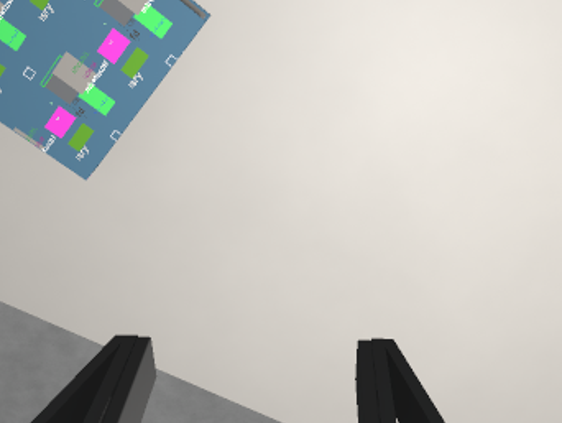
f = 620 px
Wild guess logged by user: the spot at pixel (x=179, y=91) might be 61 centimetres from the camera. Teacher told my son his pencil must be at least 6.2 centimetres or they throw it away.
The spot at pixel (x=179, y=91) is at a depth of 37.3 centimetres.
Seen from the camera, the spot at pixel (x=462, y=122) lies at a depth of 37.6 centimetres.
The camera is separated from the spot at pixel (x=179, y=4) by 33 centimetres.
